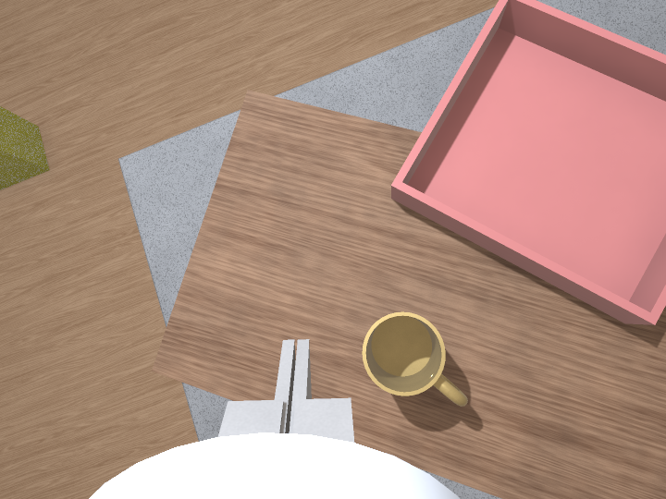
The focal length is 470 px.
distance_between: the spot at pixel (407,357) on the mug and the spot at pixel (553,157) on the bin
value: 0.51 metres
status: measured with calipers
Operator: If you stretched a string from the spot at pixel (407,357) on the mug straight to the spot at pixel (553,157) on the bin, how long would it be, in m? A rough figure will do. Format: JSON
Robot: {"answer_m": 0.51}
